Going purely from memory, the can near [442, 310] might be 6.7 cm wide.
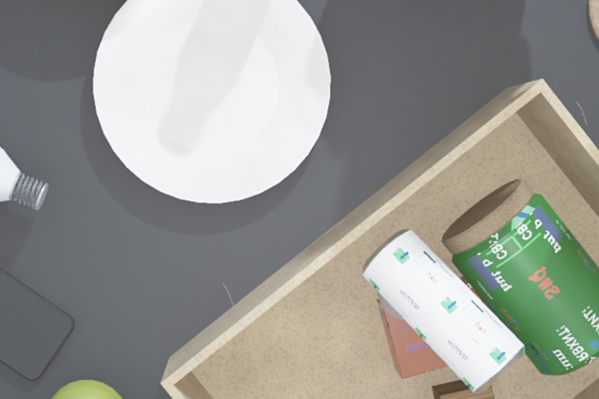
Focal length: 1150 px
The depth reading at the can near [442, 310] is 87.5 cm.
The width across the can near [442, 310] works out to 5.1 cm.
